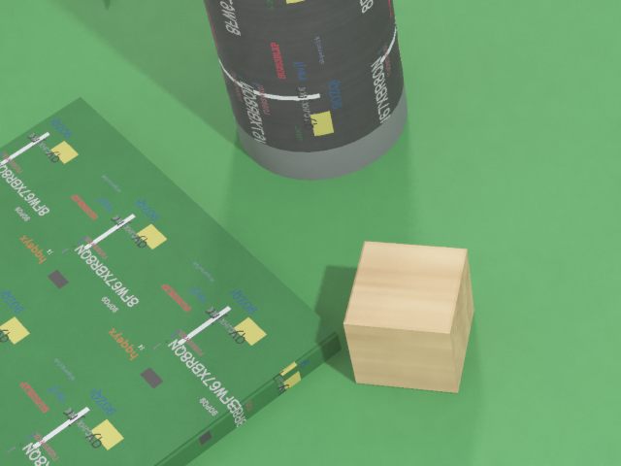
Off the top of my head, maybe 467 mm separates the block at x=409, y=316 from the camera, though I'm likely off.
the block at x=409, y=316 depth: 493 mm.
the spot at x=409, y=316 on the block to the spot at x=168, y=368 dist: 84 mm.
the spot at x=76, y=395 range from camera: 522 mm.
